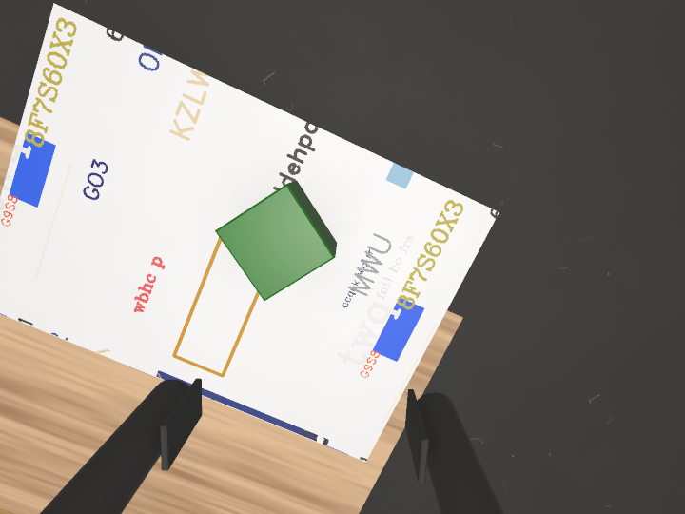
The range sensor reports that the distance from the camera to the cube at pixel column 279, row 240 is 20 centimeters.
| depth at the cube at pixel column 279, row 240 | 20 centimeters |
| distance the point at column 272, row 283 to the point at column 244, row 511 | 20.4 centimeters |
